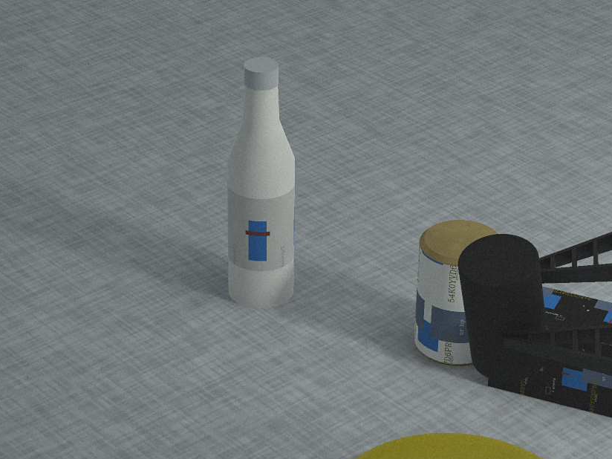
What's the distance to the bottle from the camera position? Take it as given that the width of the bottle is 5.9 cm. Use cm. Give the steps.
Physical size = 5.9 cm (your figure)
Endpoints: (227, 182), (294, 182)
Size in the image = 294 - 227 = 67 px
Focal length: about 1950 px
Distance from the camera = focal length * physical size / size in the image = 1950 * 5.9 / 67 = 171.7 cm
